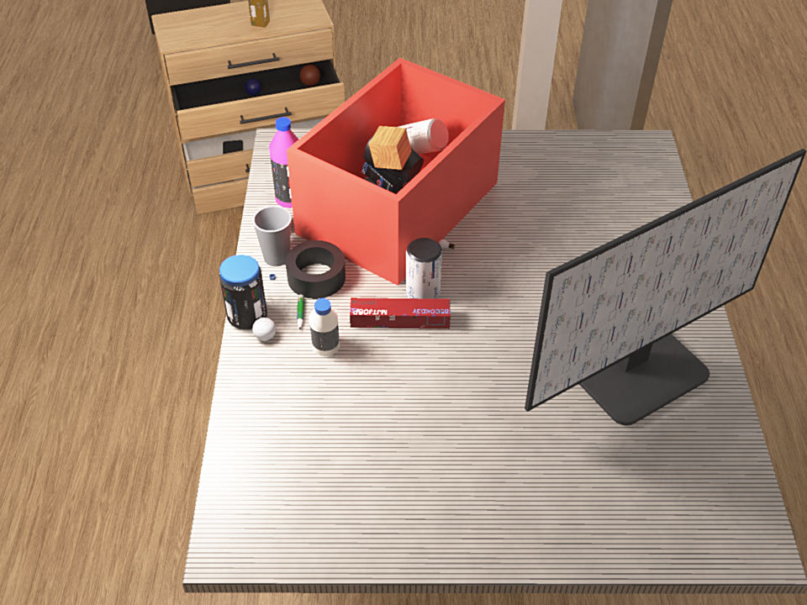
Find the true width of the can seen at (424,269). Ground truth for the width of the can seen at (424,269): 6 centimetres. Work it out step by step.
True size ≈ 6.0 cm (given)
No estimate is needed, so the answer is 6.0 cm.
